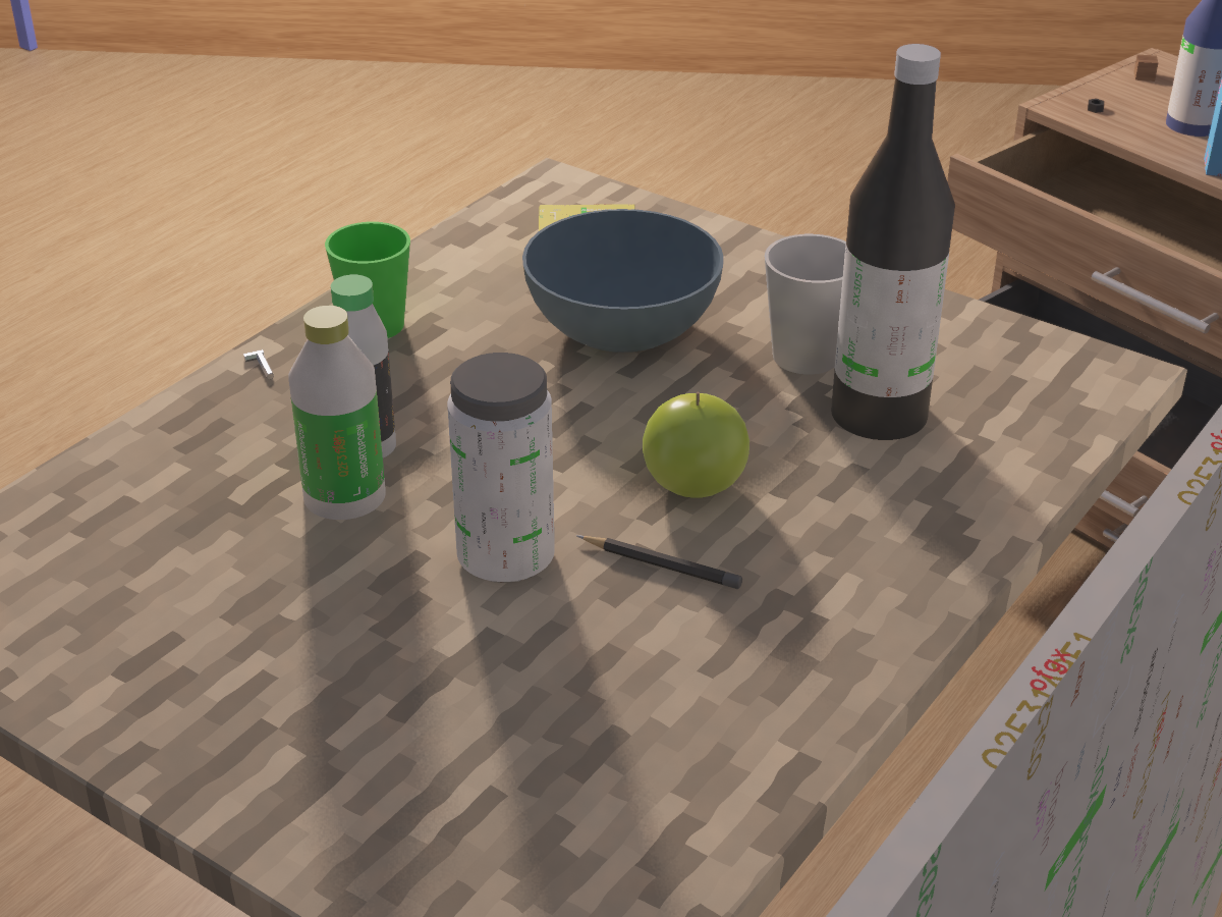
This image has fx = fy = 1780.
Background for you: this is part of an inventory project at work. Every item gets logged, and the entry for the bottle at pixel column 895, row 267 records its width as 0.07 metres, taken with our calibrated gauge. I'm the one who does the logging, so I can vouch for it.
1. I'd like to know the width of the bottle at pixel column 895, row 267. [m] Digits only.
0.07
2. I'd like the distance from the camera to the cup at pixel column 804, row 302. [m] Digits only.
1.31
